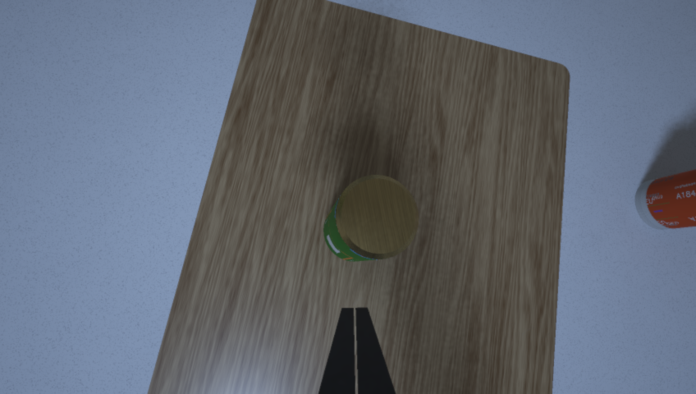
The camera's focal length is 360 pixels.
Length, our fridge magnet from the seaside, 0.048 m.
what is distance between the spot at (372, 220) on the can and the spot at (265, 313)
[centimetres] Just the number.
16.9
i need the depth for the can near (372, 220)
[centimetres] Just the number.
27.5
